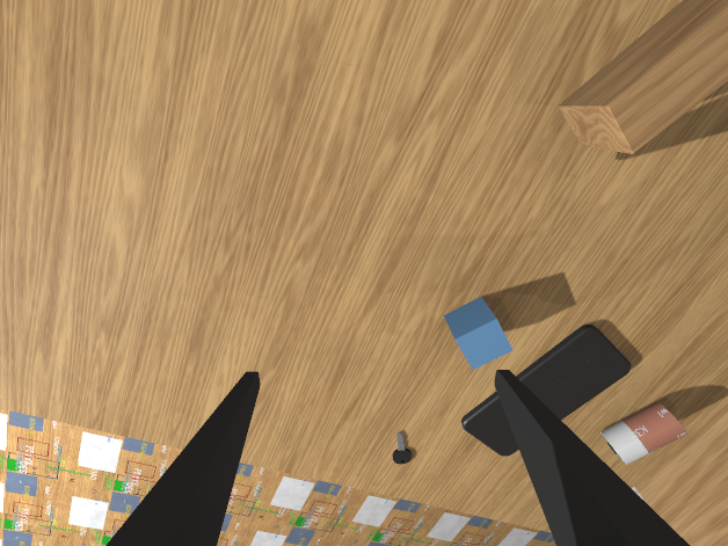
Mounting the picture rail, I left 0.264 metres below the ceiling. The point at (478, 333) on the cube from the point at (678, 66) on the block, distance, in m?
0.19 metres.
